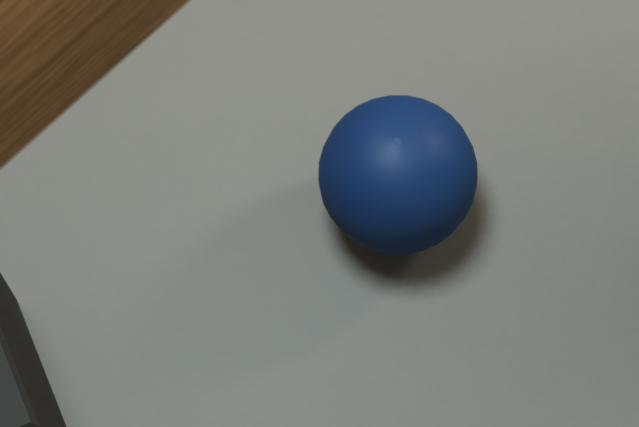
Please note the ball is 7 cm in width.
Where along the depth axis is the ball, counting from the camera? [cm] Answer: Depth: 80 cm.
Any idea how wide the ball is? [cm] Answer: No need to estimate: it's 7 cm.
